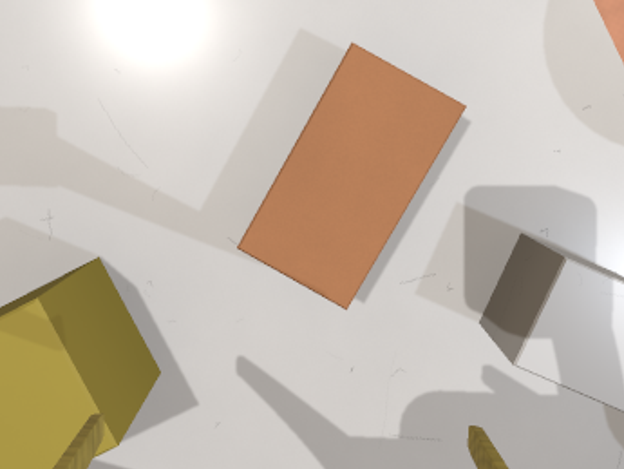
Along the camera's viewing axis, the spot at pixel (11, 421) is 15.2cm out.
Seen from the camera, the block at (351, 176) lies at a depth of 16.1cm.
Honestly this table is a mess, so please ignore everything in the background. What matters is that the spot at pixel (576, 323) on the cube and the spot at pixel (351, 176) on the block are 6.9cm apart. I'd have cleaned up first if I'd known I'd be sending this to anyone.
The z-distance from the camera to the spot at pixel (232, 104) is 17.4cm.
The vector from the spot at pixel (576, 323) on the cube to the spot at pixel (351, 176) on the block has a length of 6.9cm.
